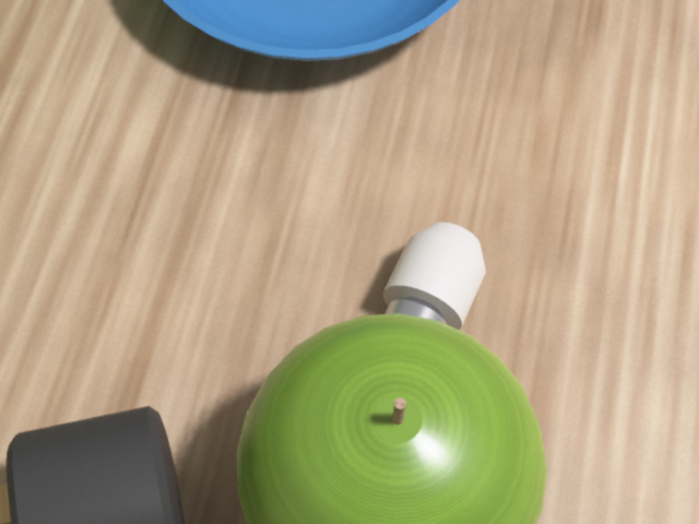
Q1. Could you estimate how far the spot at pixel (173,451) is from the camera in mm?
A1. Approximately 329 millimeters

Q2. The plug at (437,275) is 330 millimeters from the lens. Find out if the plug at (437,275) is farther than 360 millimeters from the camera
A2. No

